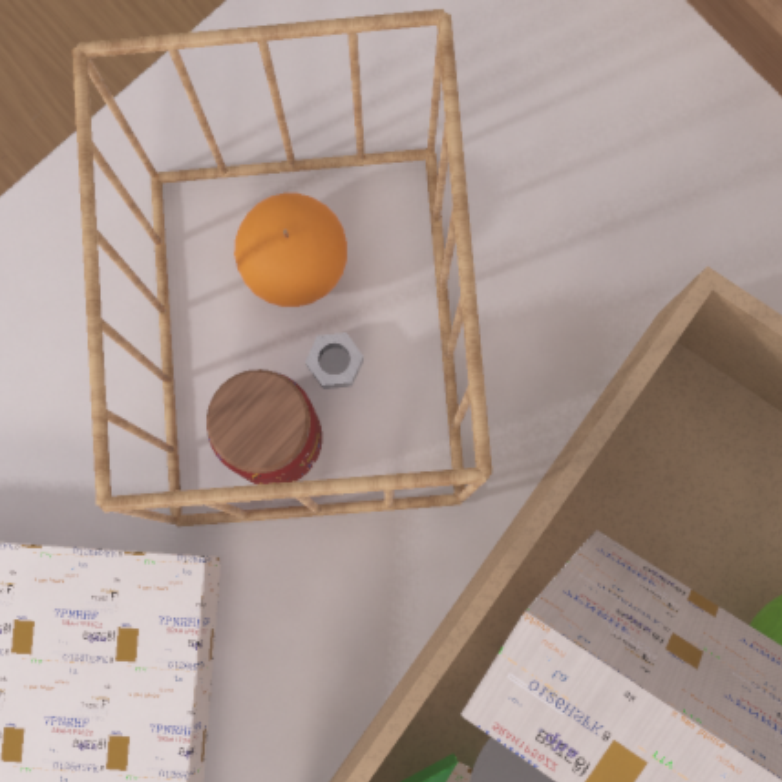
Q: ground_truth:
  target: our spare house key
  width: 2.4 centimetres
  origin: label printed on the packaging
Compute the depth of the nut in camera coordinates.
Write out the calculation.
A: Physical span: about 3.5 cm
Opposite edges: (307, 363), (362, 358)
Span in the image = sqrt((362 - 307)^2 + (363 - 358)^2) = 55 px
Focal length: about 1200 px
Distance from the camera = focal length * physical span / span in the image = 1200 * 3.5 / 55 = 76.4 cm
